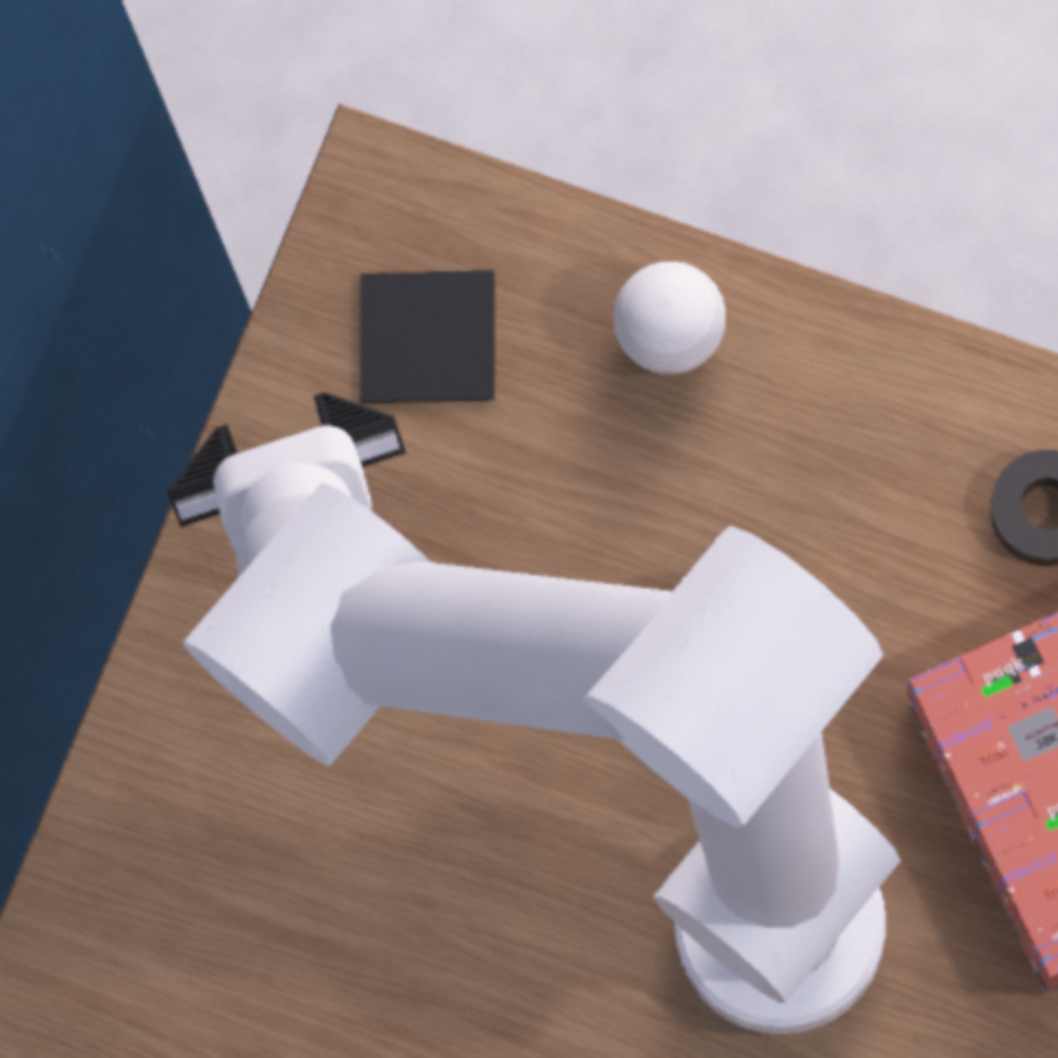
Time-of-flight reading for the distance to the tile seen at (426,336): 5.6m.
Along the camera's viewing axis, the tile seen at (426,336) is 5.6m out.
